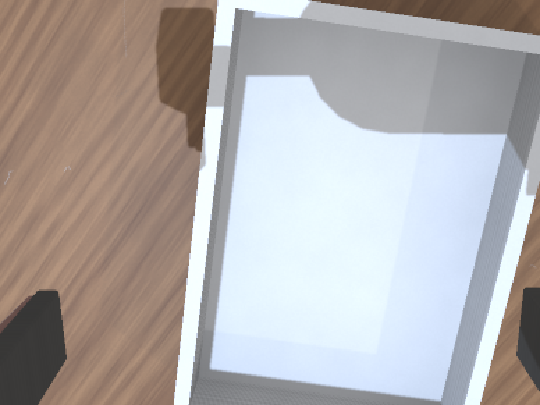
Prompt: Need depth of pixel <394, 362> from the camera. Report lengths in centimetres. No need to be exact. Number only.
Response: 23

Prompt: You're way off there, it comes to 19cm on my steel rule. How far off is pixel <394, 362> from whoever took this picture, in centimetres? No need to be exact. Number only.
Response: 19

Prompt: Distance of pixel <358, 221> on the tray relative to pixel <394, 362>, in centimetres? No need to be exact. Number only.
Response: 5

